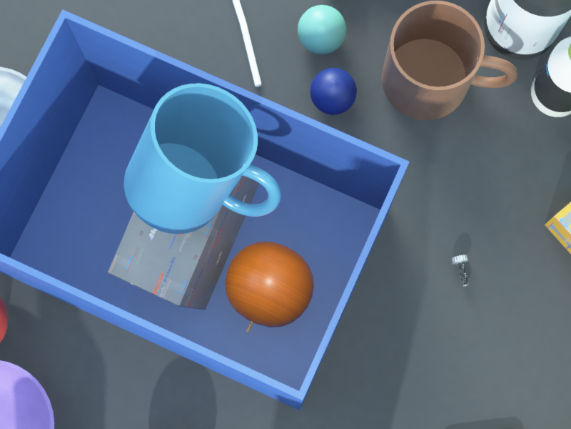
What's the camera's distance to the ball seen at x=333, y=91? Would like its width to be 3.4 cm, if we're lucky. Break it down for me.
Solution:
Actual size ≈ 4.1 cm
Edges: (310, 91), (356, 91)
Apparent size = 356 − 310 = 46 px
Focal length ≈ 1150 px
Distance from the camera = focal length × actual size ÷ apparent size = 1150 × 4.1 ÷ 46 = 102.5 cm
